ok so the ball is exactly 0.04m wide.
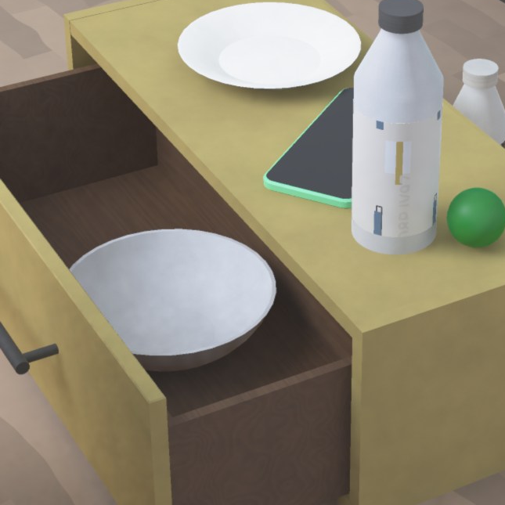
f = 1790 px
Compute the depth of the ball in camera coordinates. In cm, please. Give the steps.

Actual size ≈ 4.0 cm (given)
Opposite edges: (455, 196), (497, 238)
Apparent size = √((497 - 455)² + (238 - 196)²) = 59 px
Distance from the camera = focal length · actual size / apparent size = 1790 · 4.0 / 59 = 121.4 cm
